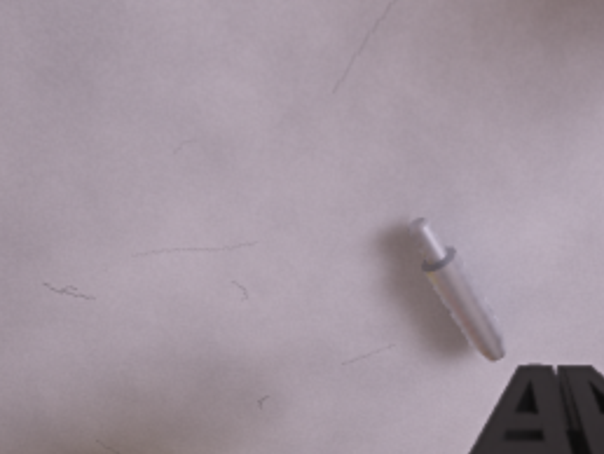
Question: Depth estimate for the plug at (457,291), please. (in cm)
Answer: Approximately 14.2 cm.

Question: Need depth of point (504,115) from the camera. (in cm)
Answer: That's 13 cm.

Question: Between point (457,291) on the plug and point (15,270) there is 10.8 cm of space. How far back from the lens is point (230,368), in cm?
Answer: 17.6 cm from the camera.

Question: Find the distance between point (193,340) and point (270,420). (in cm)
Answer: I get 3.3 cm.

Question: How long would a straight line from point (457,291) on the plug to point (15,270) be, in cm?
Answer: It's 10.8 cm.

